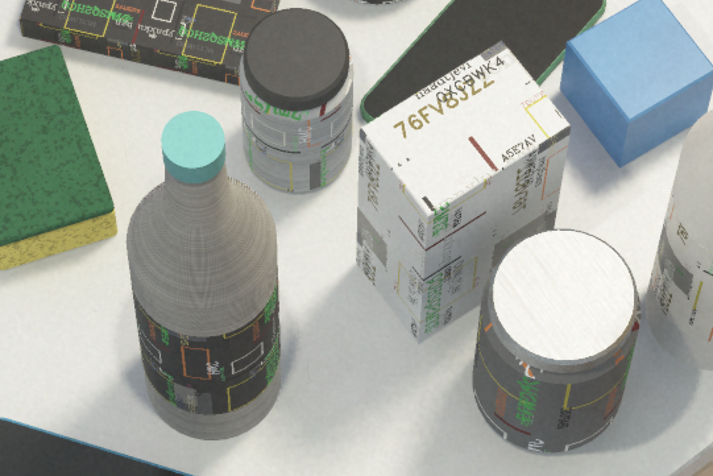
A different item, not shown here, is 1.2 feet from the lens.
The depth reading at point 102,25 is 6 feet.
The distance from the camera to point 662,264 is 5 feet.
